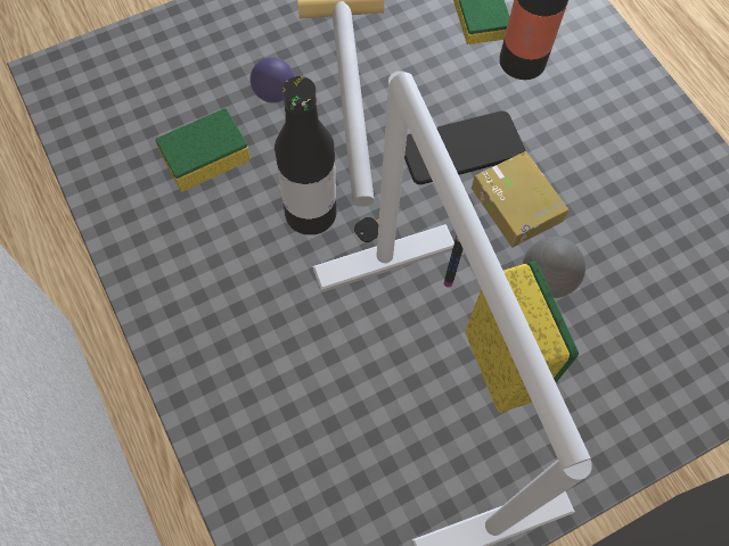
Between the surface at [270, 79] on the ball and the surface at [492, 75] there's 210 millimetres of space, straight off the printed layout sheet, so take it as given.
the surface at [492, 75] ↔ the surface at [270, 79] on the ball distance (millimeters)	210
